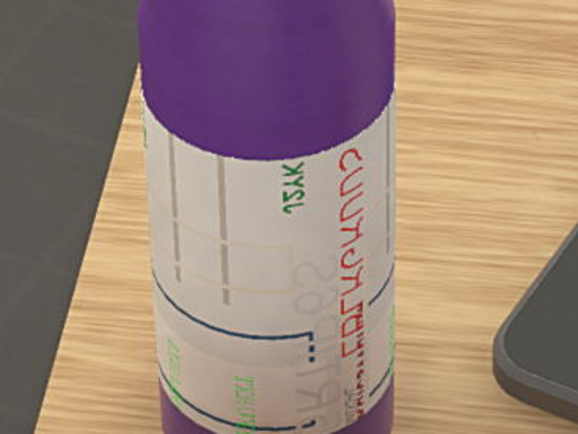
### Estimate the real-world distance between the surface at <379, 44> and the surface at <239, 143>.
around 29mm

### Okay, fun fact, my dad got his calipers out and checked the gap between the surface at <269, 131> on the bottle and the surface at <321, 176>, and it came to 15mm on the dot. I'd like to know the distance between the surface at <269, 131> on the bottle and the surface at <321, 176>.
15mm

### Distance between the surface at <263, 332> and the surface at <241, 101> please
around 54mm

